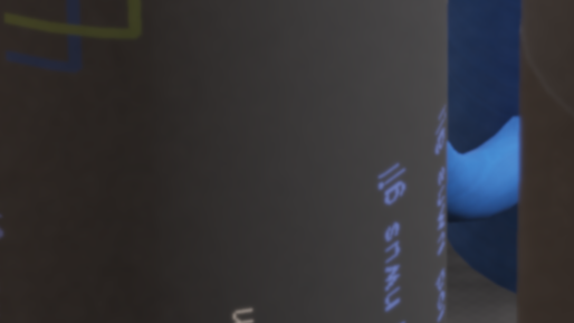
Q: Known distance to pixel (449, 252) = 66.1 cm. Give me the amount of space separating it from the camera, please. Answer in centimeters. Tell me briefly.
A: From what you told me, 66.1 centimetres.
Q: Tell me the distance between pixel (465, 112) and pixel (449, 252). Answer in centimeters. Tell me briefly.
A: Straight line: 2.2 centimetres.
